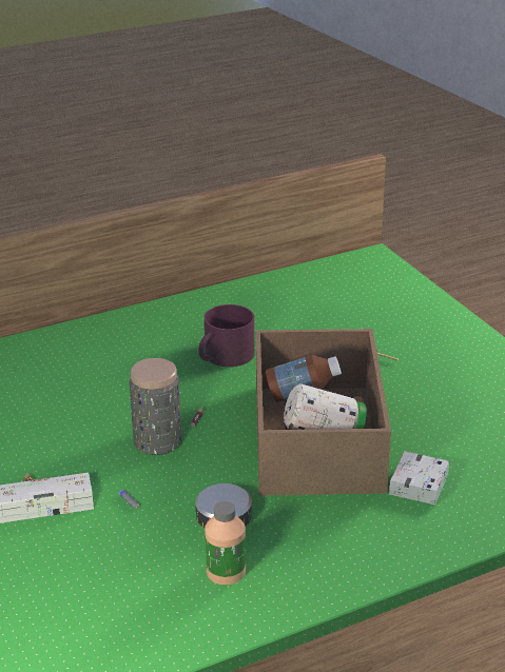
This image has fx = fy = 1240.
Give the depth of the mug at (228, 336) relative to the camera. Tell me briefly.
Looks like 7.2 feet.
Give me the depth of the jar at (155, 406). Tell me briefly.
Roughly 6.4 feet from the viewpoint.
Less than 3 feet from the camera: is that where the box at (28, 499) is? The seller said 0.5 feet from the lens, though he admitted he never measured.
No.
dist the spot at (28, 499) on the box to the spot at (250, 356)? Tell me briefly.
Looks like 1.8 feet.
